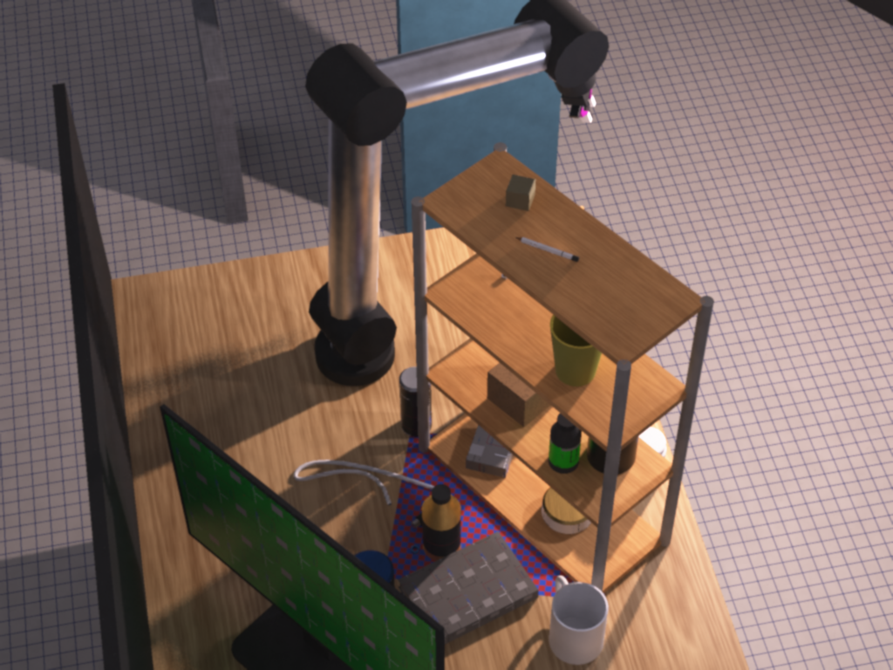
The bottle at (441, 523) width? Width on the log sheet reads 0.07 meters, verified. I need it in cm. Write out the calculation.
True size = 7.0 cm (given)
There's nothing to calculate: the width is 7.0 cm.
